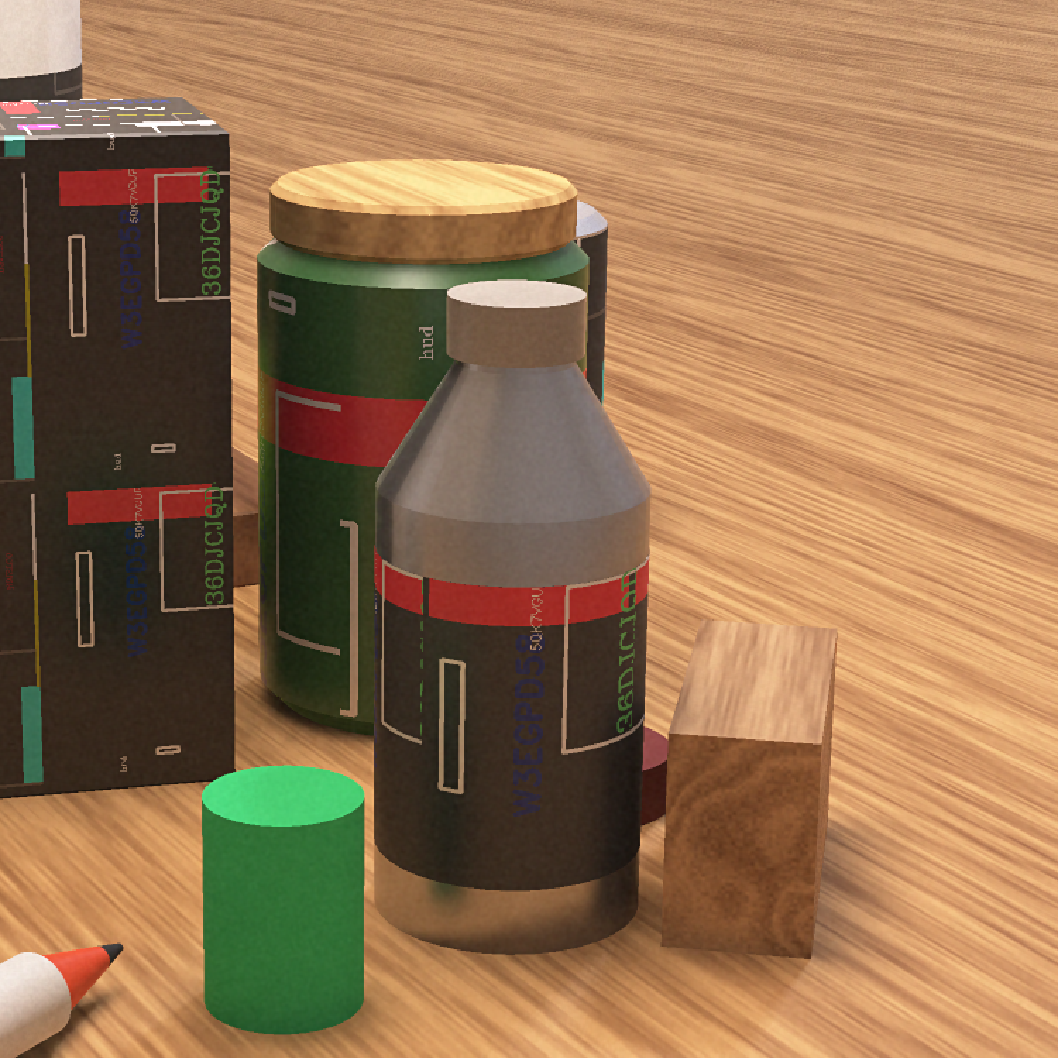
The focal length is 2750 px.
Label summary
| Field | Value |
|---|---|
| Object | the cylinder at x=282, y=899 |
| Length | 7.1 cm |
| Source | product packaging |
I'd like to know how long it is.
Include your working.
True size = 7.1 cm (from the question)
So the length is 7.1 cm.
